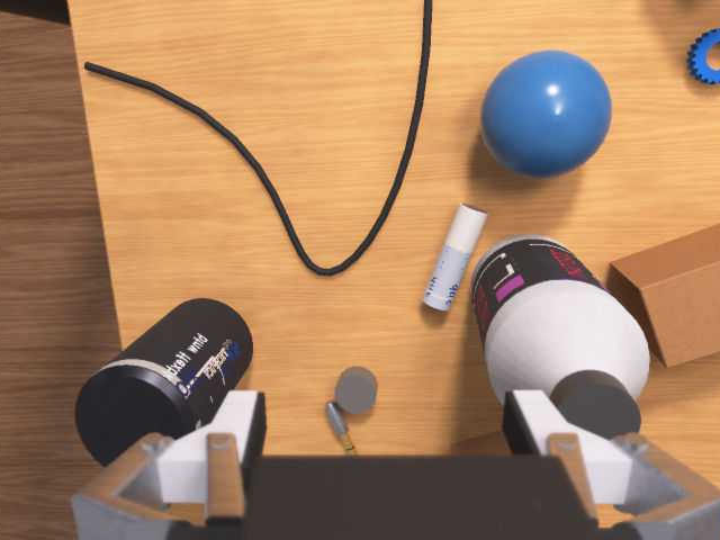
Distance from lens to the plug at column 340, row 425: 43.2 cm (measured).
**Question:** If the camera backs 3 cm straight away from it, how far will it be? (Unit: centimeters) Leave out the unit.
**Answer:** 46.2

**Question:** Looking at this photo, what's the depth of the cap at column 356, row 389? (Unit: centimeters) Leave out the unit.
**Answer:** 41.8

